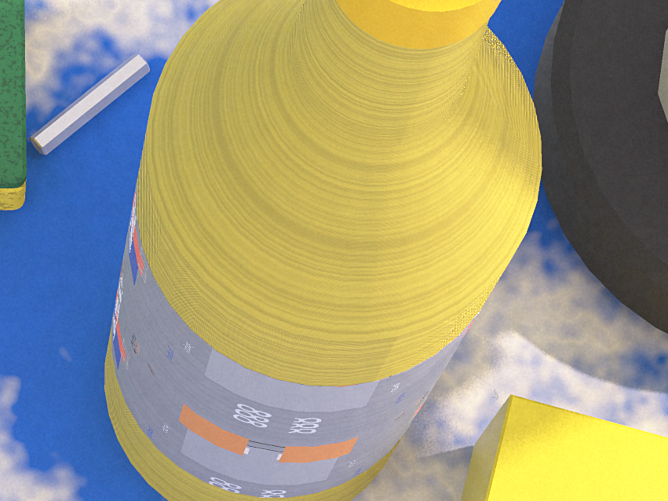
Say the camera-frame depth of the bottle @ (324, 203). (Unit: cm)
55.4
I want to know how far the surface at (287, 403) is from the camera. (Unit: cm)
63.3
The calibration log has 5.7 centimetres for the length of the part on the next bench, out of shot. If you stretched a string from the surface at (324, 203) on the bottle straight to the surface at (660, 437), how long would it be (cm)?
19.2
